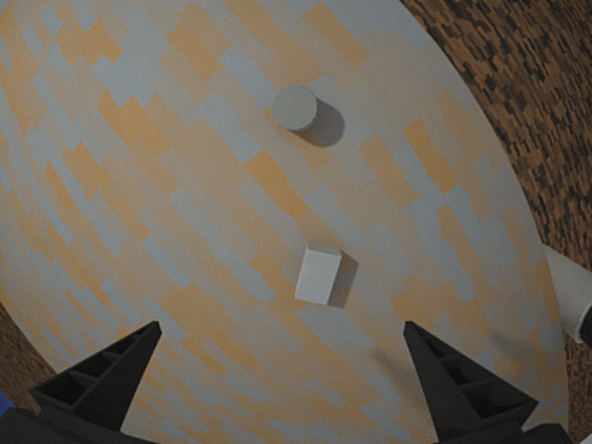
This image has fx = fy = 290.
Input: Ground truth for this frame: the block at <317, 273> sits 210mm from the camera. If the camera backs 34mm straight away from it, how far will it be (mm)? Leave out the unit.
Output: 244
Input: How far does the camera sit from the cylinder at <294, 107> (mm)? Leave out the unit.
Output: 174
